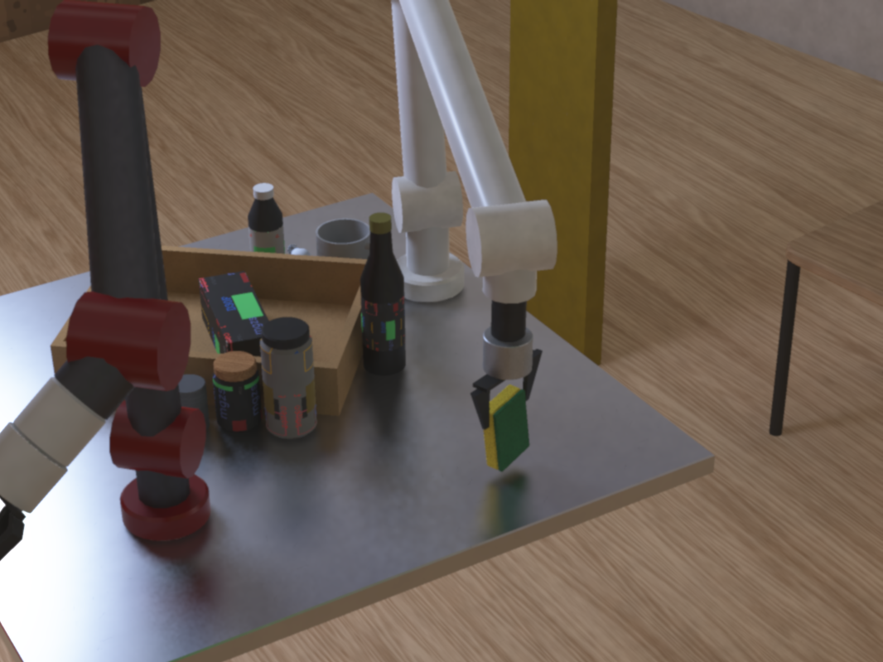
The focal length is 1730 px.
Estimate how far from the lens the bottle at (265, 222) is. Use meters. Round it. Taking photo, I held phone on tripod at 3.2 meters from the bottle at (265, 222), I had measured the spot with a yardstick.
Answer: 3.2
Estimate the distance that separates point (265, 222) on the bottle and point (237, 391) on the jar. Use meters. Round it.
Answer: 0.5
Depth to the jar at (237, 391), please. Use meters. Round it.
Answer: 2.8
